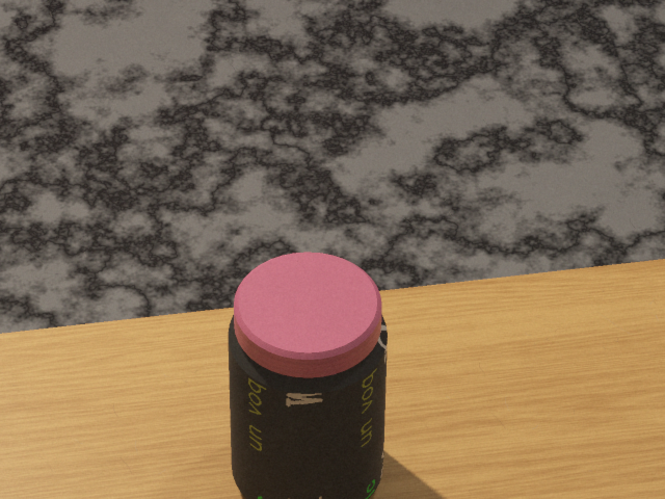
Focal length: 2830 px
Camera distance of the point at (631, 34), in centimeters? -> 239.1 cm
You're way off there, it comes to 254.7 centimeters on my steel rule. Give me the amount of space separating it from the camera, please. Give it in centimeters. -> 254.7 cm
